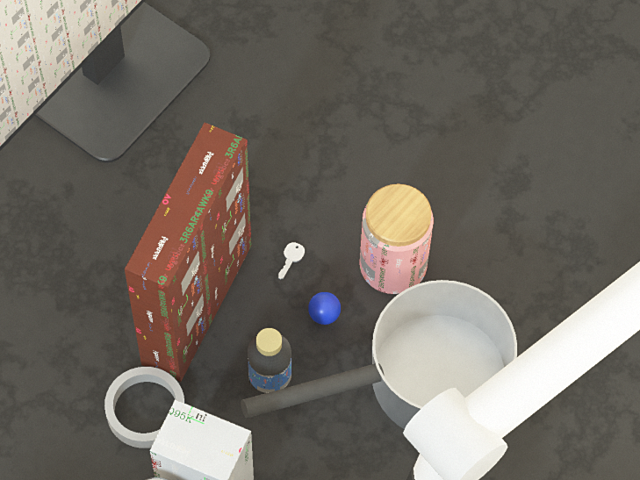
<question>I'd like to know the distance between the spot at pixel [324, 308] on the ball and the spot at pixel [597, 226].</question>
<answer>0.37 m.</answer>
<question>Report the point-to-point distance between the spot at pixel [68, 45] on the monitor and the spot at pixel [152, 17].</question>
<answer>0.24 m.</answer>
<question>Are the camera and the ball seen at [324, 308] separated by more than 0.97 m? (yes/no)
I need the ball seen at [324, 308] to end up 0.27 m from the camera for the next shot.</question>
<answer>Yes.</answer>
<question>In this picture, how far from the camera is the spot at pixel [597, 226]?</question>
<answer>2.54 m.</answer>
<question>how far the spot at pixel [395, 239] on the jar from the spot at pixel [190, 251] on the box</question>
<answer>0.27 m.</answer>
